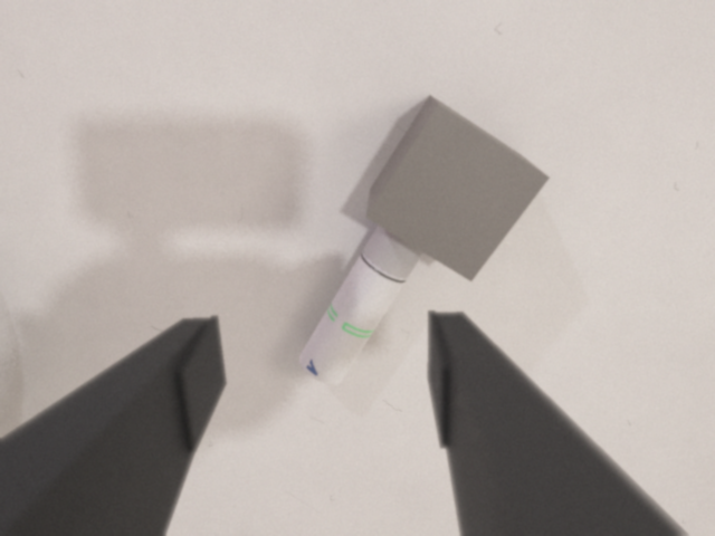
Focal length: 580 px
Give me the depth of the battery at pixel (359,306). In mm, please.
Around 198 mm.

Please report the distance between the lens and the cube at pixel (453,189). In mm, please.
Around 163 mm.

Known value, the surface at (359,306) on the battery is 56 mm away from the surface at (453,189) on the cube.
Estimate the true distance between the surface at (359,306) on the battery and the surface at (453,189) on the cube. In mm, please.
56 mm.

